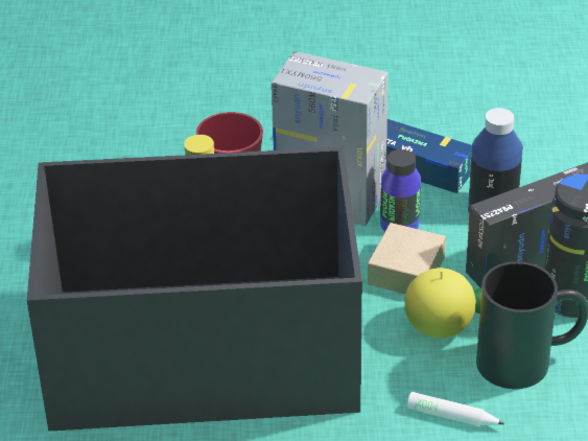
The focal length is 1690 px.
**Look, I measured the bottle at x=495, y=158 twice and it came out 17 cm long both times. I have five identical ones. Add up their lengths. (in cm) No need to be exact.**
85 cm

